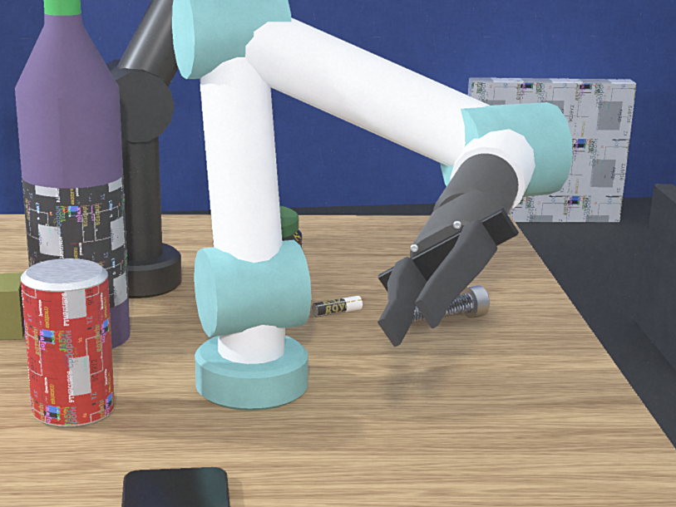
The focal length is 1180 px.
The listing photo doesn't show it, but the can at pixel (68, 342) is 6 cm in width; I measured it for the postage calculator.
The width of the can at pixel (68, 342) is 6 cm.
